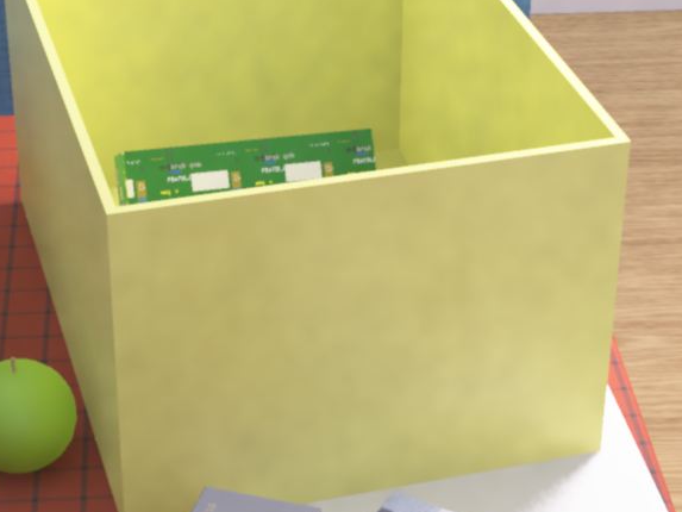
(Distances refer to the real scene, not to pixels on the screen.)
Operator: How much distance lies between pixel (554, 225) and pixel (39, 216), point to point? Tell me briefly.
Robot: The 3D distance between pixel (554, 225) and pixel (39, 216) comes to 41 cm.
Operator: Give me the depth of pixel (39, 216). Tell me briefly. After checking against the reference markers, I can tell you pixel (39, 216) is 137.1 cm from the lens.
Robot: Measured from the camera, pixel (39, 216) is 137.1 cm away.
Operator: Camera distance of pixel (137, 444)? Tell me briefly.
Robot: The camera sees pixel (137, 444) at a depth of 113.3 cm.
